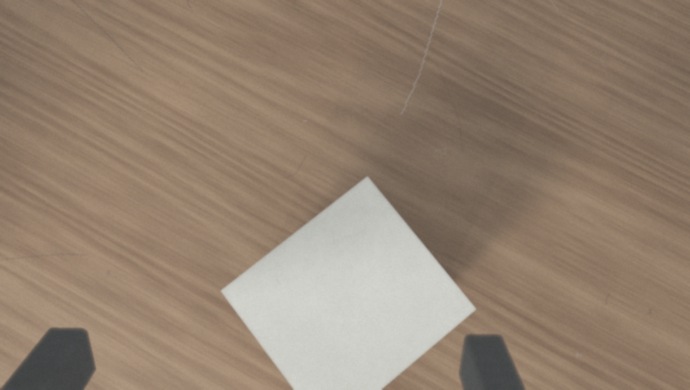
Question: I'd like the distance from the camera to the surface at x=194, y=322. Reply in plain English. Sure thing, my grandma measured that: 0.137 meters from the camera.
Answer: The camera is separated from the surface at x=194, y=322 by 0.137 meters.

